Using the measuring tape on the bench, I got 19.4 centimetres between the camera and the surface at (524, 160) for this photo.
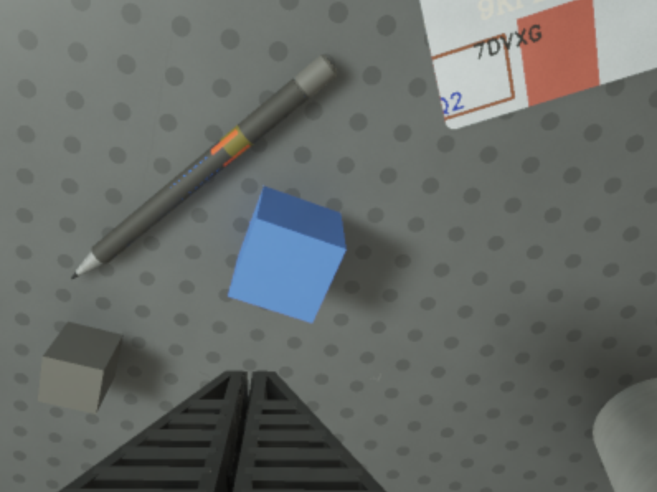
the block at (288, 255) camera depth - 17.3 centimetres
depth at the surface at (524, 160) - 19.4 centimetres
